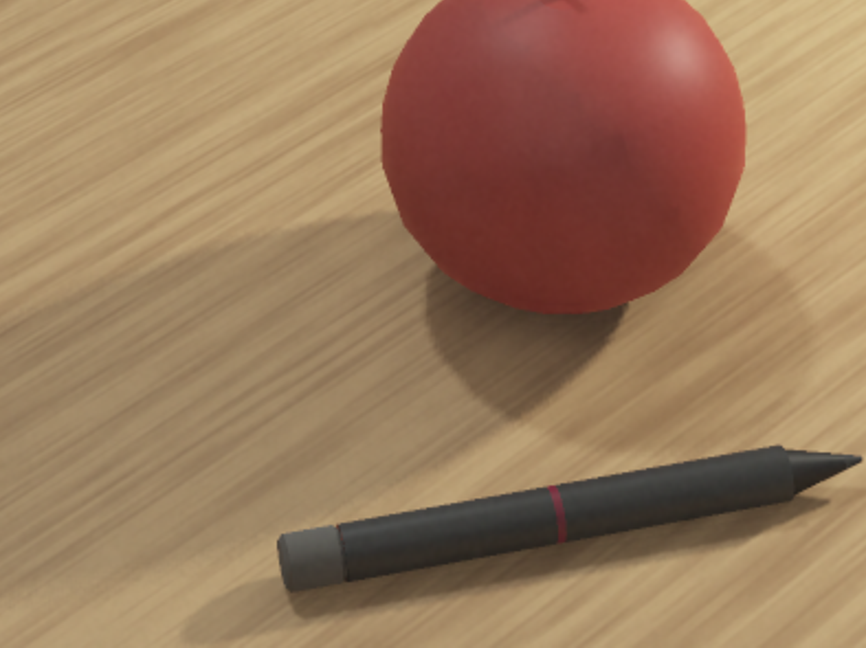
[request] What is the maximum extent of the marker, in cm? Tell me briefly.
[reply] Roughly 12 centimeters.
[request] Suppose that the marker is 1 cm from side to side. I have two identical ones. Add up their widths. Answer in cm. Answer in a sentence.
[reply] It works out to 2 centimeters.
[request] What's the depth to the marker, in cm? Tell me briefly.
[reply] Depth: 55.7 centimeters.
